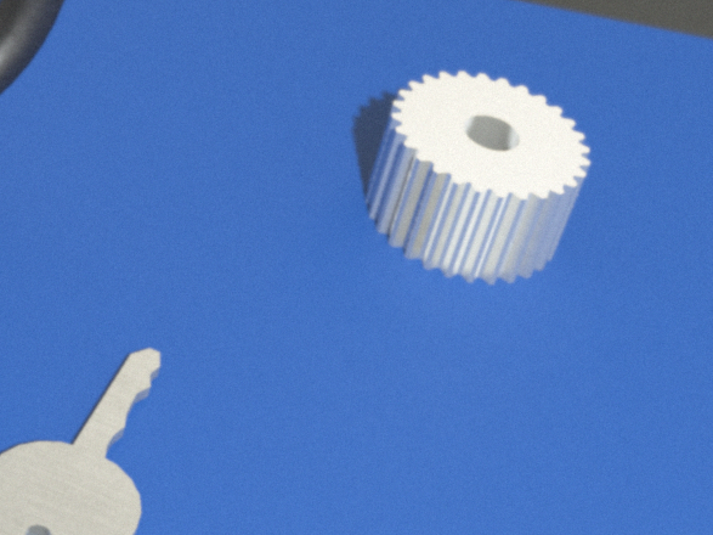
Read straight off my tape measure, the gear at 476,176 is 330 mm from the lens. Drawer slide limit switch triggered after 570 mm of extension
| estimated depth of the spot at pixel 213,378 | 306 mm. |
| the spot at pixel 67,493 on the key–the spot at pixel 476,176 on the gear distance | 94 mm. |
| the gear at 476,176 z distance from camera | 330 mm. |
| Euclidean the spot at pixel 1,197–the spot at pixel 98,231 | 17 mm. |
